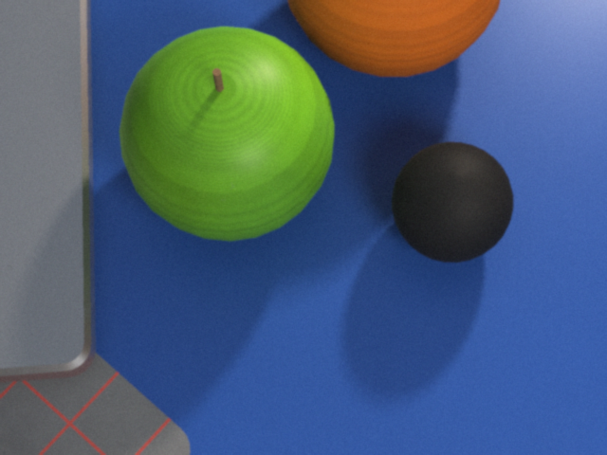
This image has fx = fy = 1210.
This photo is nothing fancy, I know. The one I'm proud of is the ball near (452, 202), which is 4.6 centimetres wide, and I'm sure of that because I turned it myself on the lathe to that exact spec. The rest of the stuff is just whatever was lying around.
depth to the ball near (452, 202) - 45.1 centimetres
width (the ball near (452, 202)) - 4.6 centimetres
